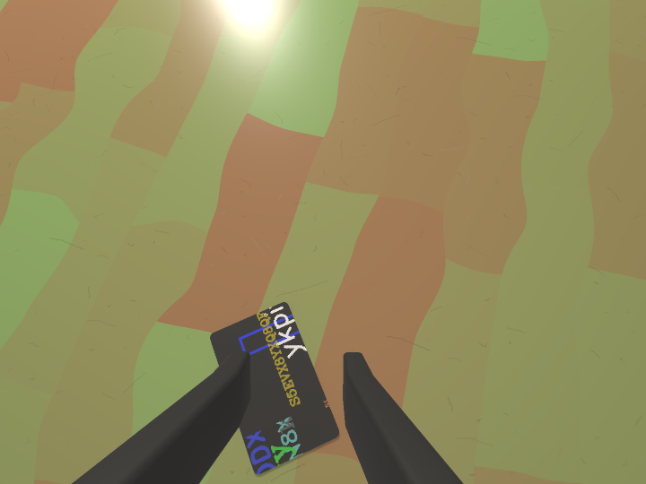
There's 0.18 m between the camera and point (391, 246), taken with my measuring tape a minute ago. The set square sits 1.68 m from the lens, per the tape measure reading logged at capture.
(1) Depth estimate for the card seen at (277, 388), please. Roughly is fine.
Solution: 0.16 m
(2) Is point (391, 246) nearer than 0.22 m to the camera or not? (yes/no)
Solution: yes
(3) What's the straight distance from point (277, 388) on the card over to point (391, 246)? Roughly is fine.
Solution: 0.09 m
